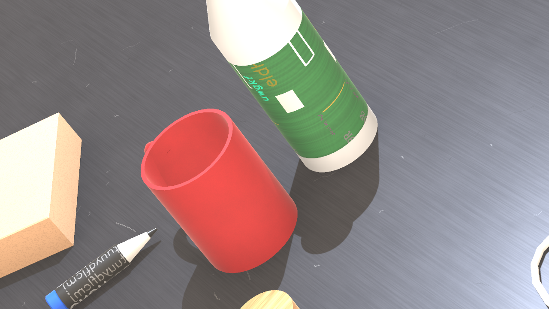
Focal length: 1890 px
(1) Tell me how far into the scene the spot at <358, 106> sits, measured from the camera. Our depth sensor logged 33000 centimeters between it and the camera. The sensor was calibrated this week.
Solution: Roughly 130.4 centimeters. The 33000 centimeters figure must have the wrong number or unit.
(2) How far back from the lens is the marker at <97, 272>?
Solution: ~135 centimeters
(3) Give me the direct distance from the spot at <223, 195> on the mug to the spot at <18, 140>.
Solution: ~29.4 centimeters
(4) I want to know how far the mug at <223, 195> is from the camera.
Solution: ~124.8 centimeters
